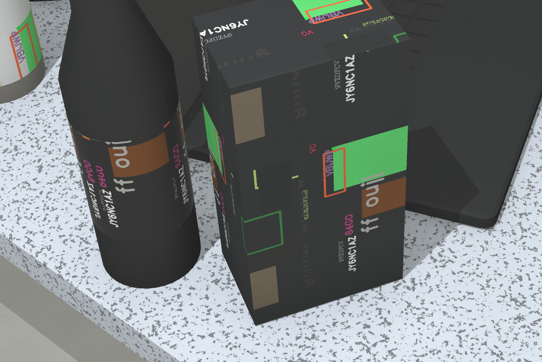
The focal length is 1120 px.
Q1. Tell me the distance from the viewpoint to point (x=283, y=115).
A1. Approx. 20.9 inches

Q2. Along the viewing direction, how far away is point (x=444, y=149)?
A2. Approx. 27.8 inches

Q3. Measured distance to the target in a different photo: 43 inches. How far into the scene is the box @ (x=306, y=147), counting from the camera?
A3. Approx. 21.6 inches

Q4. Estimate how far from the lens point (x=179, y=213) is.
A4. Approx. 24.6 inches

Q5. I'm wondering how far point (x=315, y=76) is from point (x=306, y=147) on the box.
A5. Approx. 1.7 inches

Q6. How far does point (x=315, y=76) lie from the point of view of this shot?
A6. Approx. 20.5 inches

